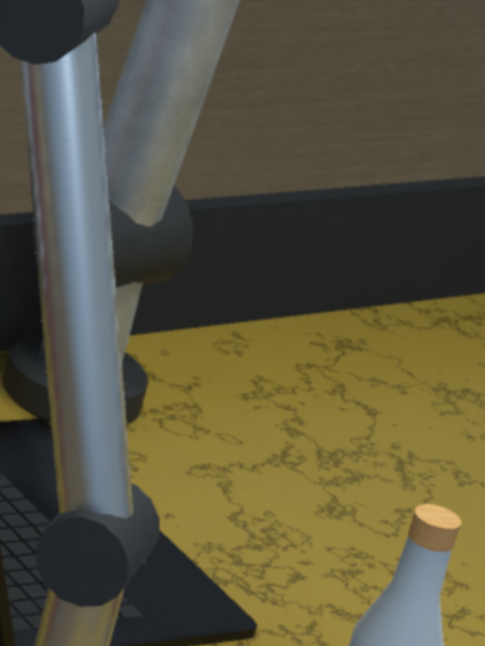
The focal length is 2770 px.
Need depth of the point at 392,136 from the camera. Approx. 5.57 m
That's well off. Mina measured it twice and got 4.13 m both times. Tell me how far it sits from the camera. 4.13 m
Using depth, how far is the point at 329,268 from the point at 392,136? Approx. 2.21 m
